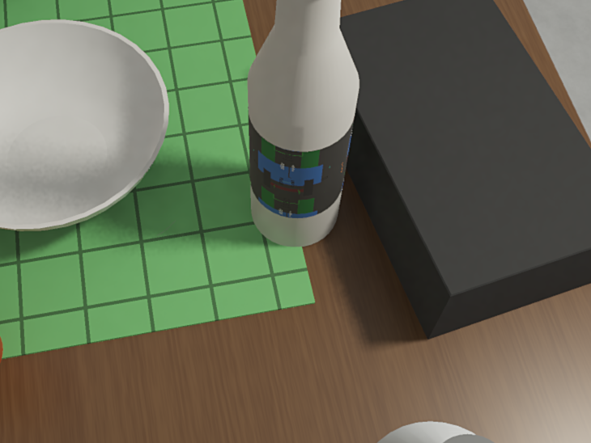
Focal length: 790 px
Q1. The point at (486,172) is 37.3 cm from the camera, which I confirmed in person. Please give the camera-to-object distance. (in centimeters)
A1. It's 37.3 cm away.

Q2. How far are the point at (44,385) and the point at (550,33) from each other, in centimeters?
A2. 96.3 cm

